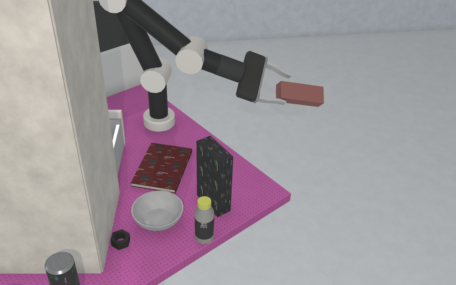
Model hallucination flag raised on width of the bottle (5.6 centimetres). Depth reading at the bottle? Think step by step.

True size ~ 4.3 cm
Opposite edges: (194, 220), (213, 220)
Size in pixels = 213 - 194 = 19 px
Focal length ~ 500 px
Distance = focal length * true size / size in pixels = 500 * 4.3 / 19 = 113.2 cm
